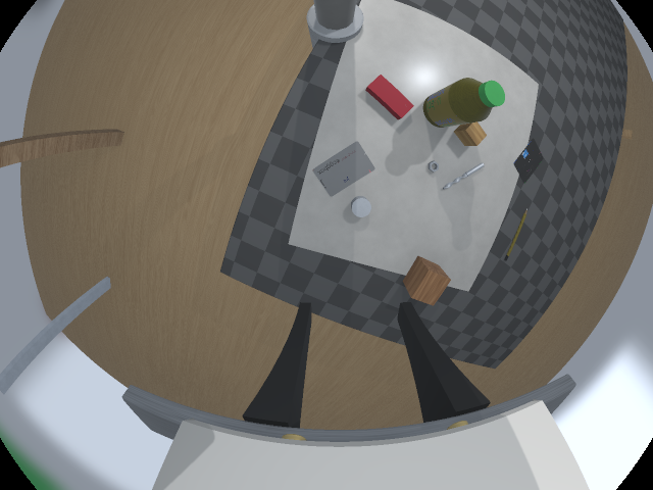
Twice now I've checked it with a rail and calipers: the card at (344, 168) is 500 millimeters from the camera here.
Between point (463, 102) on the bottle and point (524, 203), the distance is 425 millimeters.
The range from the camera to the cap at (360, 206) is 502 millimeters.
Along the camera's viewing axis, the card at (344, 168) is 500 millimeters out.
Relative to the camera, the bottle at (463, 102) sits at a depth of 291 millimeters.
